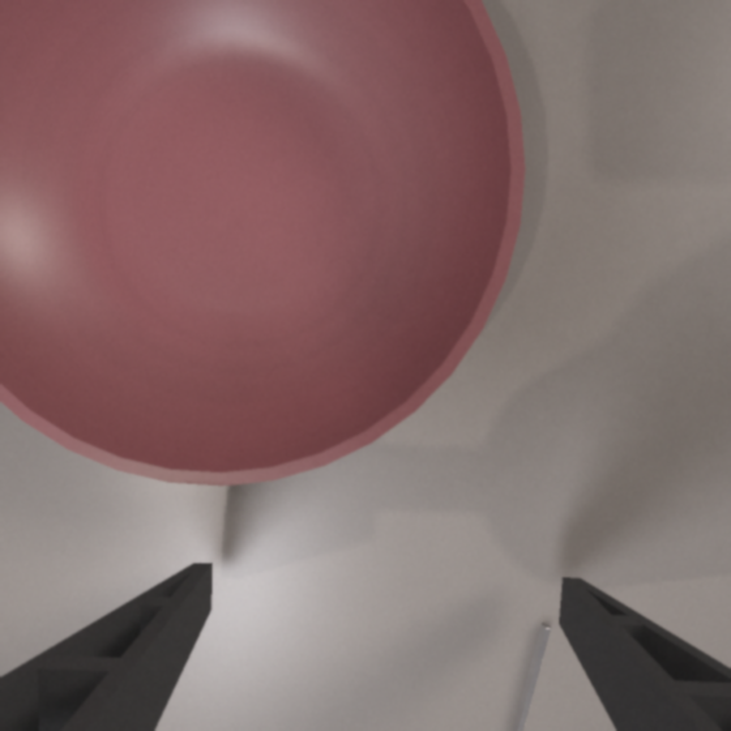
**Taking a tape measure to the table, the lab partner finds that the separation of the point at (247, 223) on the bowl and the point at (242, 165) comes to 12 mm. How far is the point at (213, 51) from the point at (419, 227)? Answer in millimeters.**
55

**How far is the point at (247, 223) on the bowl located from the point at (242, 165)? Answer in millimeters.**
12

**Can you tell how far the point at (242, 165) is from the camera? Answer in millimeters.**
105

